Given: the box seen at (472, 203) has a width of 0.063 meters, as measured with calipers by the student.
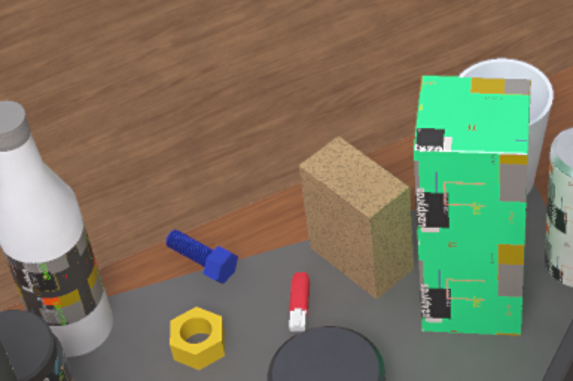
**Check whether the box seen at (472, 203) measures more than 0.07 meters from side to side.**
No

